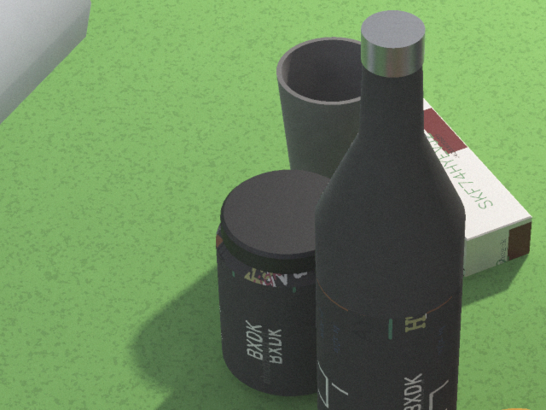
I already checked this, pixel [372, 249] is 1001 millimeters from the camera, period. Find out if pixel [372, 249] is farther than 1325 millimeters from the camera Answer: no
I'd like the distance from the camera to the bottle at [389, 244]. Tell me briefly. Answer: The scene depth at the bottle at [389, 244] is 999 millimeters.
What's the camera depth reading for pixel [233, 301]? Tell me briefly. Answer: The z-distance from the camera to pixel [233, 301] is 1157 millimeters.
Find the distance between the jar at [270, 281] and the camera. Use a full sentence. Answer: Seen from the camera, the jar at [270, 281] lies at a depth of 1130 millimeters.
